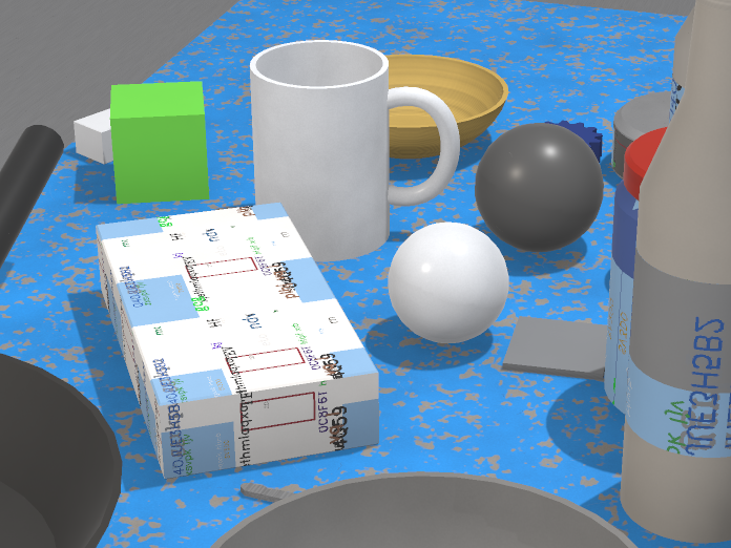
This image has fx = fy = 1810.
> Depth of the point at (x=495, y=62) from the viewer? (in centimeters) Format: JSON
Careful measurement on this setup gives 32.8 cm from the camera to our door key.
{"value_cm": 118.9}
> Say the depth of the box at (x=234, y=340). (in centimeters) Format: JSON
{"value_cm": 78.2}
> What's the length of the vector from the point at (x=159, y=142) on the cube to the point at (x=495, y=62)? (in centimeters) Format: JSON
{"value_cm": 29.4}
